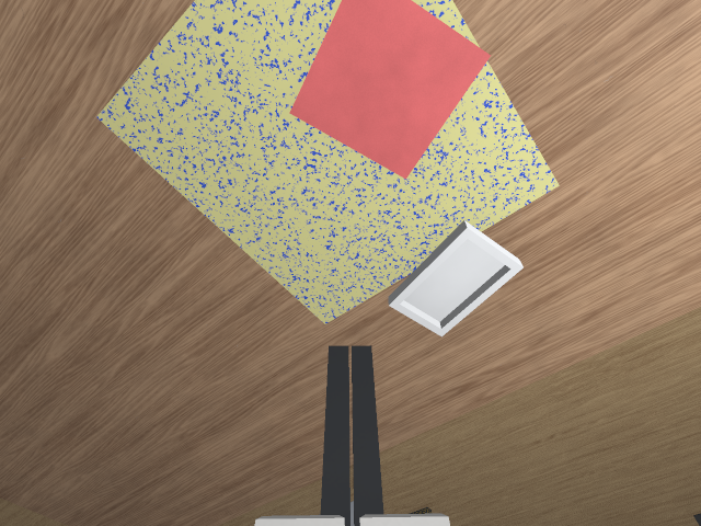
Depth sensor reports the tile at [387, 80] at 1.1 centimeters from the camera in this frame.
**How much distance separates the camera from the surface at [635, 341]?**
127.6 centimeters

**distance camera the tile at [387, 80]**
It looks closer to 29 centimeters, so I'd double-check that 1.1 centimeters.

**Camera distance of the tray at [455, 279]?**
38.7 centimeters

